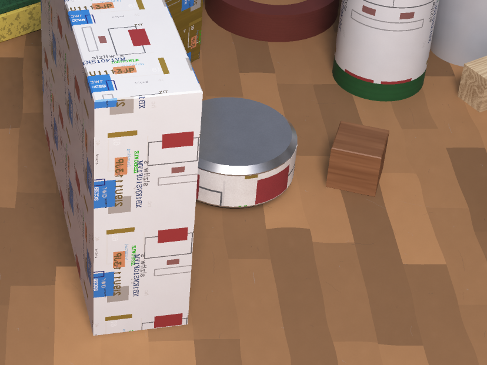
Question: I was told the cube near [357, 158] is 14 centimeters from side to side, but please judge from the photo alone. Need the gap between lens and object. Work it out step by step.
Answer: Actual size ~ 3.4 cm
Opposite edges: (331, 153), (382, 163)
Size in the image = sqrt((382 - 331)**2 + (163 - 153)**2) = 52 px
Focal length ~ 1330 px
Distance from the camera = focal length * actual size / size in the image = 1330 * 3.4 / 52 = 87.0 cm
